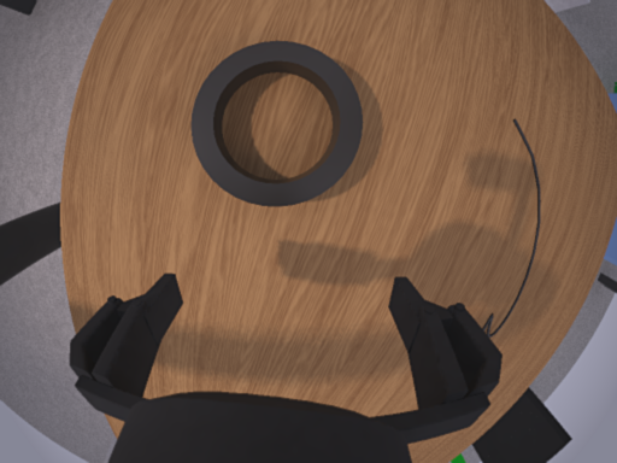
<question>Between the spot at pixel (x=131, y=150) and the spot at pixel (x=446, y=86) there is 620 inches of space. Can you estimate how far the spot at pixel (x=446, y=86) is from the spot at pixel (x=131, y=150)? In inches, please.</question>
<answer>Roughly 9.8 inches. The 620 inches figure must have the wrong number or unit.</answer>
